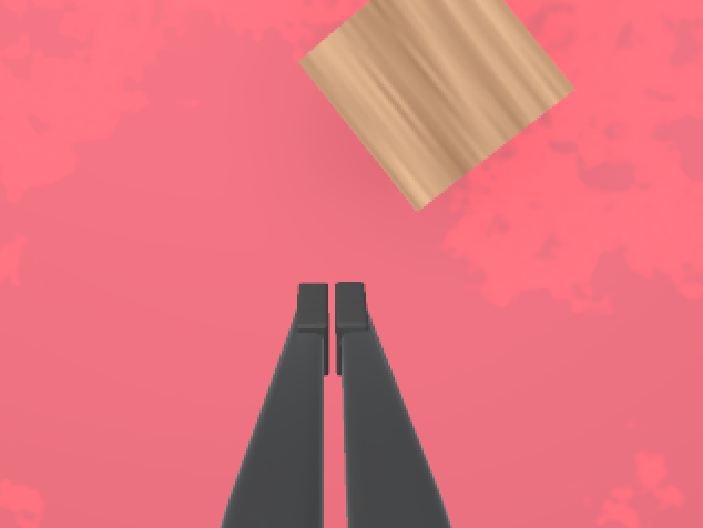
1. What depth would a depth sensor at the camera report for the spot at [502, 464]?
0.216 m
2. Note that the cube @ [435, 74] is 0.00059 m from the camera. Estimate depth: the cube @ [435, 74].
0.00059 m can't be right. It looks like about 0.162 m.
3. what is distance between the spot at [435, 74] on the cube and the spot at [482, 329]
0.075 m
